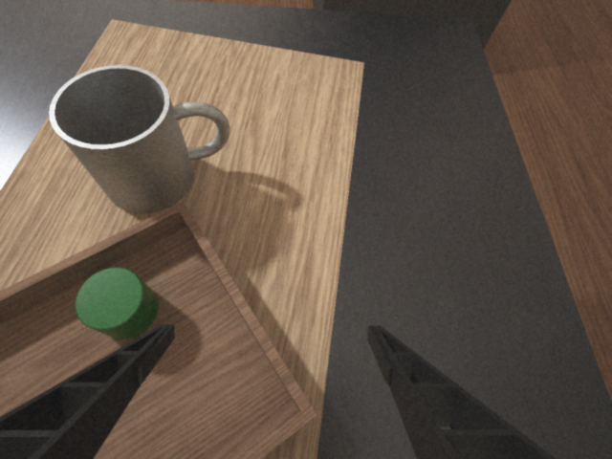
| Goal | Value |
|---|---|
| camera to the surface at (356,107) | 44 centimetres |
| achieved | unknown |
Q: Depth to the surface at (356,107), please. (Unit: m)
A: About 0.361 m from the camera.
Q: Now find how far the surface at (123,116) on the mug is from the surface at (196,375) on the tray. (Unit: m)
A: approx 0.207 m
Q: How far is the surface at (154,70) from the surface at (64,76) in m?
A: Close to 0.085 m.
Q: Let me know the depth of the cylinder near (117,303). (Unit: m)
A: Estimated at 0.221 m.
